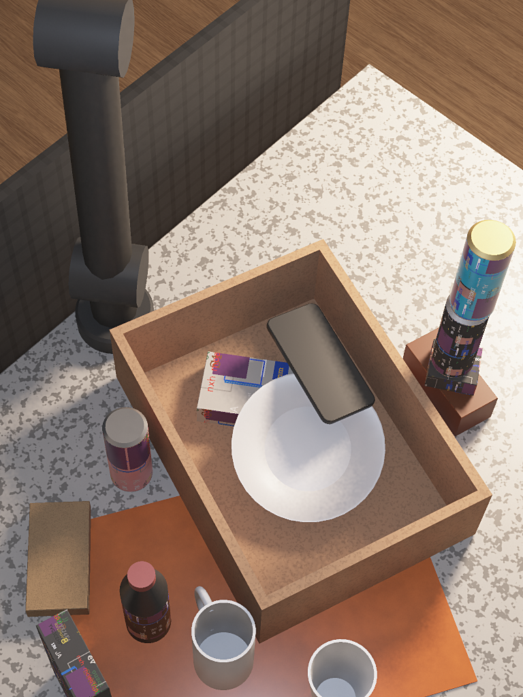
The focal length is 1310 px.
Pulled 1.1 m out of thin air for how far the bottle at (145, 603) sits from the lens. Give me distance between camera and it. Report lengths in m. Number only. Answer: 1.43
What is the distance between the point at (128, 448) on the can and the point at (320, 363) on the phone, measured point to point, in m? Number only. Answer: 0.27
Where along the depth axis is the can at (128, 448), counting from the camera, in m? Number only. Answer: 1.52
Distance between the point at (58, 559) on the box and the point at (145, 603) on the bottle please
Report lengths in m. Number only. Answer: 0.17
